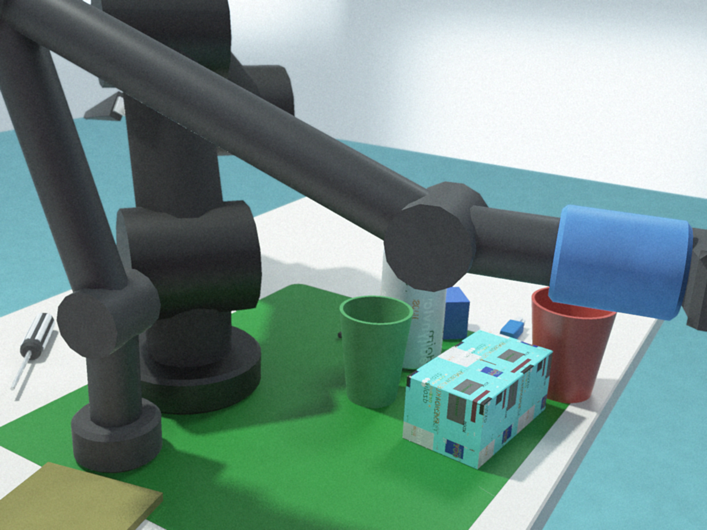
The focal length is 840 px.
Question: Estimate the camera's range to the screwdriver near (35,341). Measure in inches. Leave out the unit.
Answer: 32.8

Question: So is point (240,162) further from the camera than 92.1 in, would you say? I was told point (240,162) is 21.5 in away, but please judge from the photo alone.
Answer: yes

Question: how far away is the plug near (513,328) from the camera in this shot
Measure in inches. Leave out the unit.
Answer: 36.5

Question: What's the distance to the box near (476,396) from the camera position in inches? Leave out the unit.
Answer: 26.8

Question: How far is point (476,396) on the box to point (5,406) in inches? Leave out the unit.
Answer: 16.5

